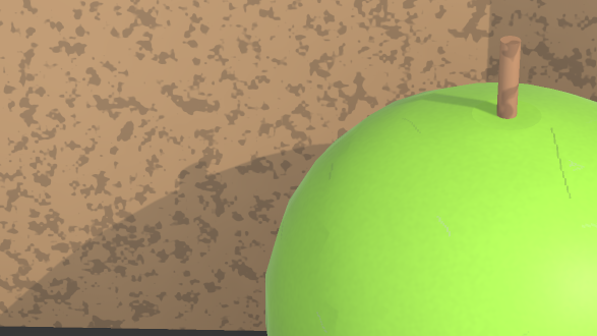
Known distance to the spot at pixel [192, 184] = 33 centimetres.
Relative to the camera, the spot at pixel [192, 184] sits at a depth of 33 centimetres.
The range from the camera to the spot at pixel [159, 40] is 32 centimetres.
